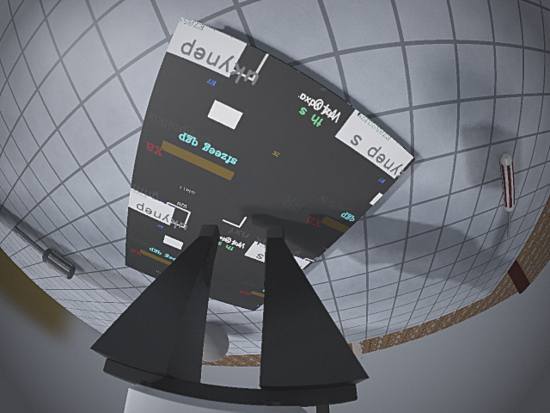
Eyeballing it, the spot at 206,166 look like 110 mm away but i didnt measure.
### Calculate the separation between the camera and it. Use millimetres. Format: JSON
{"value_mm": 119}

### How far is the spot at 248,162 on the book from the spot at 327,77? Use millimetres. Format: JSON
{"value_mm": 61}

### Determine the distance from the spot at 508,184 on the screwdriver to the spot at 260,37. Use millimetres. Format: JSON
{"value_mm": 218}

